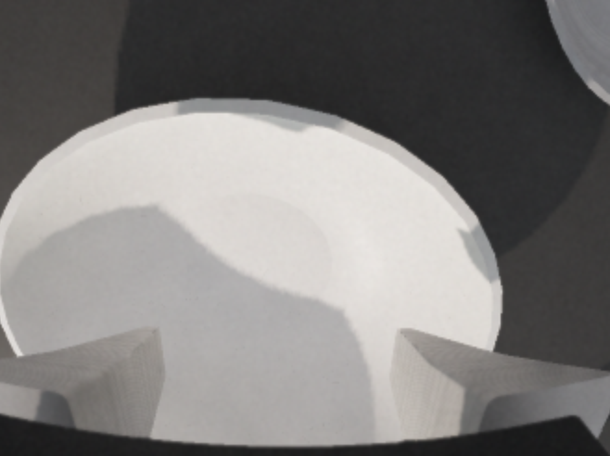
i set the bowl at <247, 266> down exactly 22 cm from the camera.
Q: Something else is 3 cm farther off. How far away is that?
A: 25 cm
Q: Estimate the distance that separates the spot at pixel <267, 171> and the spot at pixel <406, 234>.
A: About 6.7 cm
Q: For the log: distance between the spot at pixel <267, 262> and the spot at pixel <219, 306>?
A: About 4.2 cm
